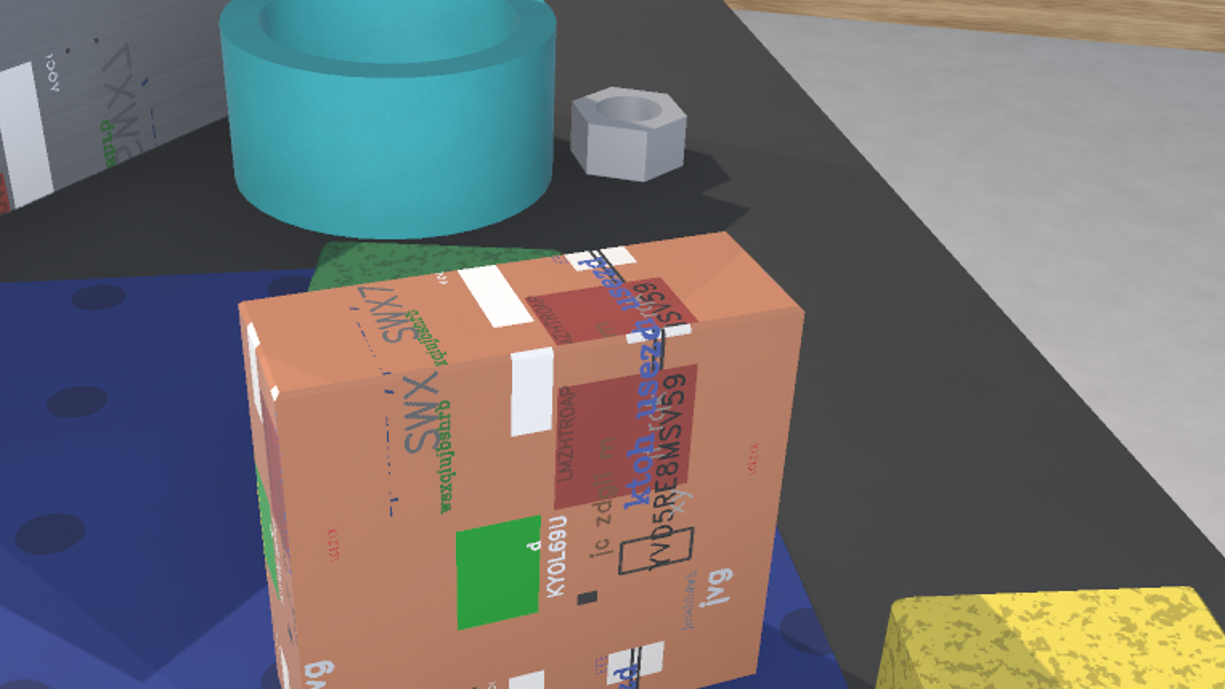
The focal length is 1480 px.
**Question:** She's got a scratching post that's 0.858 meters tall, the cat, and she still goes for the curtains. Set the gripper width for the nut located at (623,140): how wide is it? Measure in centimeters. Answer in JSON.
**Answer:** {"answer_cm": 3.6}

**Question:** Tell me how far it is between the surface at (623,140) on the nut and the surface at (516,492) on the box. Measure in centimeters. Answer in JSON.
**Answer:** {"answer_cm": 24.2}

